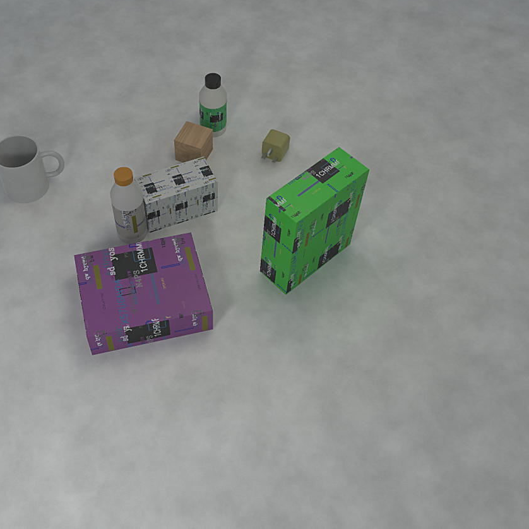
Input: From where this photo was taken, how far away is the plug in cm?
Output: 131.3 cm
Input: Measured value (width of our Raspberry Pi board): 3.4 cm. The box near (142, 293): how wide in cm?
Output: 19.4 cm
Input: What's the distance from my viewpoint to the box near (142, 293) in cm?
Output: 110.4 cm
